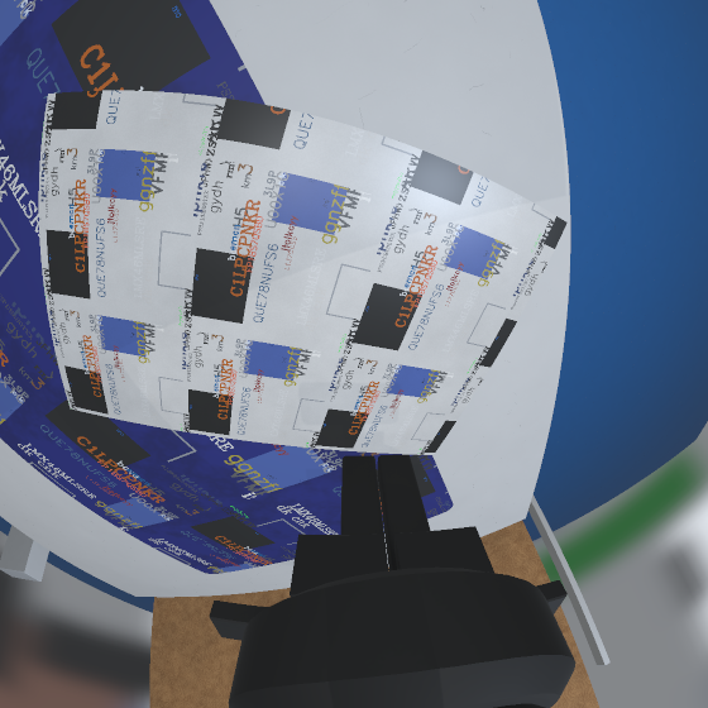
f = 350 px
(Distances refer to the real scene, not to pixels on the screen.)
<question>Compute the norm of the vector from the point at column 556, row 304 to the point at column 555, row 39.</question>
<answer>1.313 meters</answer>
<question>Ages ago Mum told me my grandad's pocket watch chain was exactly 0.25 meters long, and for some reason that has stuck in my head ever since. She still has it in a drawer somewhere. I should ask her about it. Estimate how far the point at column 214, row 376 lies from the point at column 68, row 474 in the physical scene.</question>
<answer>0.217 meters</answer>
